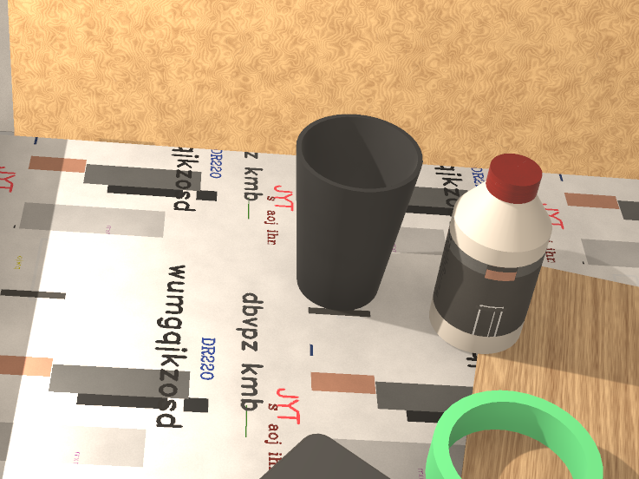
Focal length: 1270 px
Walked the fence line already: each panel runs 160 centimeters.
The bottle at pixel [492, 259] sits 73 centimeters from the camera.
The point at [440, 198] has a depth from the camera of 89.4 centimeters.
